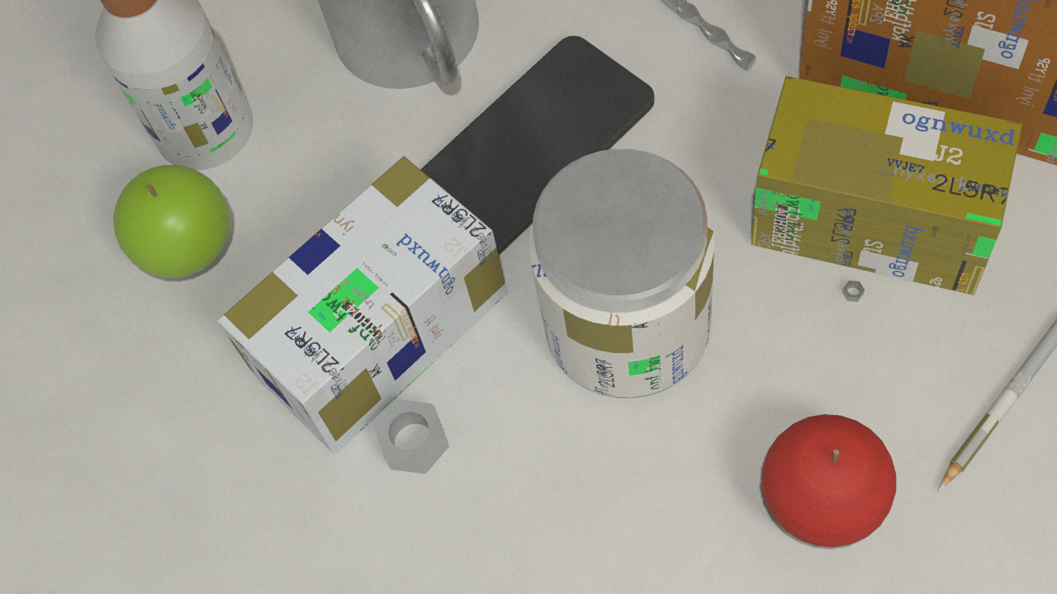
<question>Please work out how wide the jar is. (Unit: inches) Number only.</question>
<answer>3.3</answer>
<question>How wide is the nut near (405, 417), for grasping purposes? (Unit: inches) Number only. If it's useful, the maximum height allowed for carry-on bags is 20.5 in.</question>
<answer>1.3</answer>
